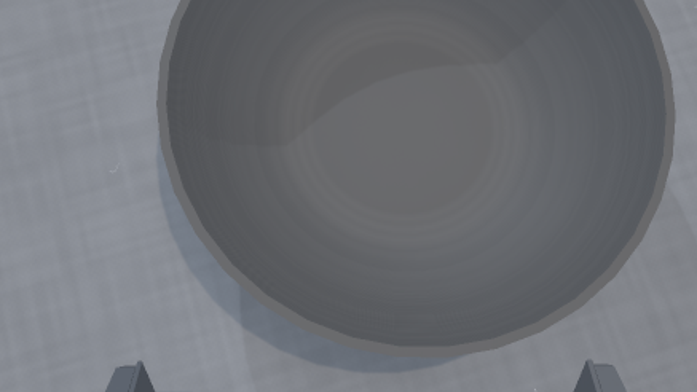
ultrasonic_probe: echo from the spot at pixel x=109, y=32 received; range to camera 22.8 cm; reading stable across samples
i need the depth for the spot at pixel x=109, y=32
22.8 cm

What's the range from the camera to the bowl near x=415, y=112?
22.3 cm

